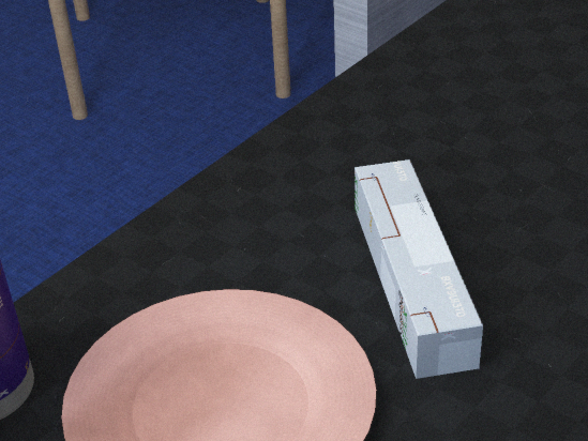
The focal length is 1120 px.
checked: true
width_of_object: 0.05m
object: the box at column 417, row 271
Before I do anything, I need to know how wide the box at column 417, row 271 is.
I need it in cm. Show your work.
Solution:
Physical size: about 5.0 cm, as given
Answer: 5.0 cm
